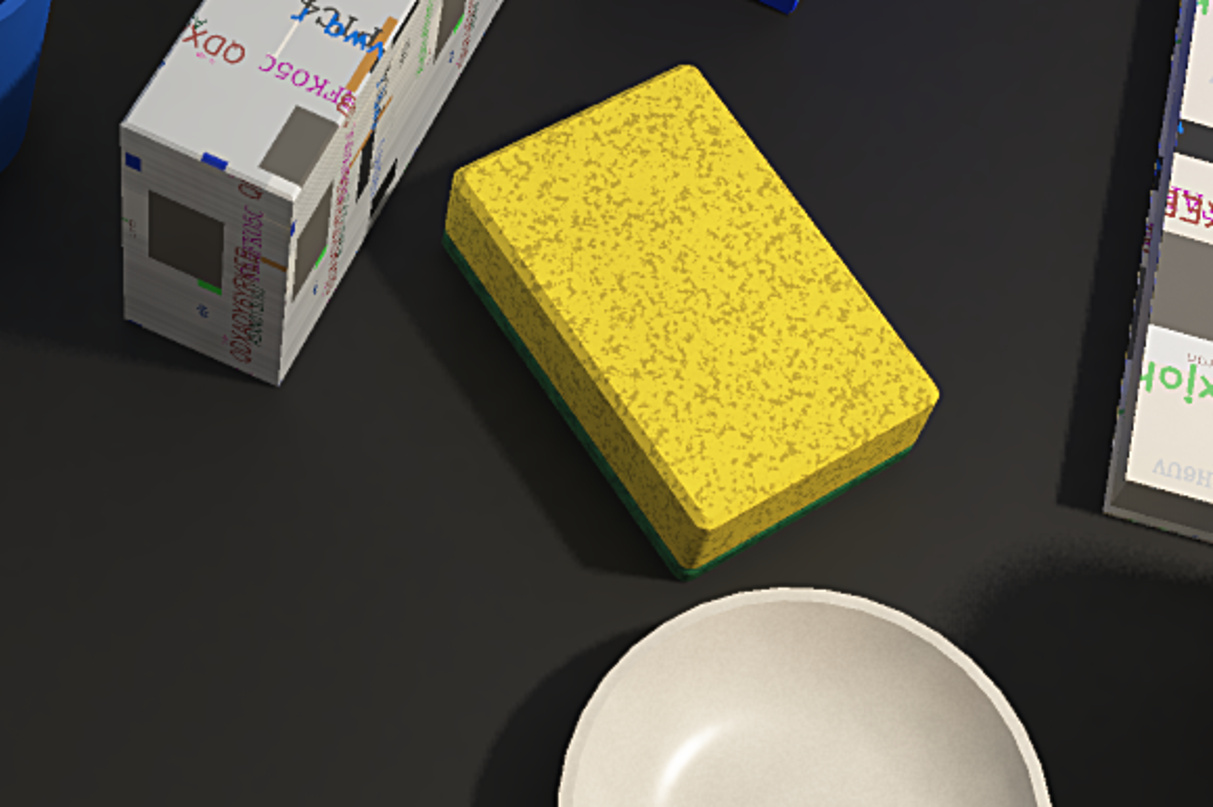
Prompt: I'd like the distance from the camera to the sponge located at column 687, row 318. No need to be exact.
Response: Looks like 0.61m.

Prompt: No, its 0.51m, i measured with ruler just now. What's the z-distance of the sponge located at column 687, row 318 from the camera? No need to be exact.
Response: That's 0.51m.

